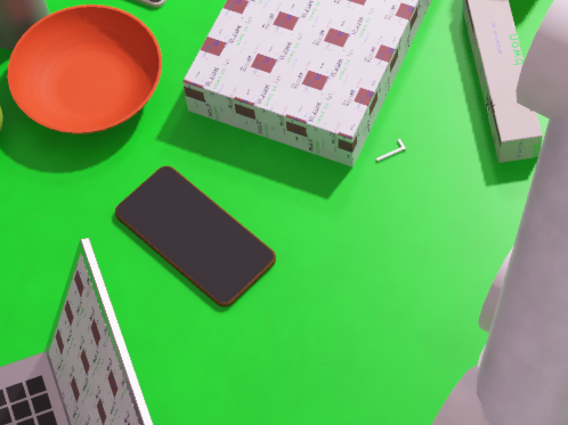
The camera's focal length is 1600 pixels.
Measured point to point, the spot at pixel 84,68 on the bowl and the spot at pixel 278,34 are 8.3 inches apart.
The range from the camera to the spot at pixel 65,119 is 65.3 inches.
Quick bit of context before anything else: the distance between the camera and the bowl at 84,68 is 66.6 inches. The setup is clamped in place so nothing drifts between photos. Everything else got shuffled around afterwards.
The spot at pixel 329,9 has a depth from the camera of 64.9 inches.
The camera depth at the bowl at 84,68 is 66.6 inches.
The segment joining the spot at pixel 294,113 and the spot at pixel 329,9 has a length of 5.1 inches.
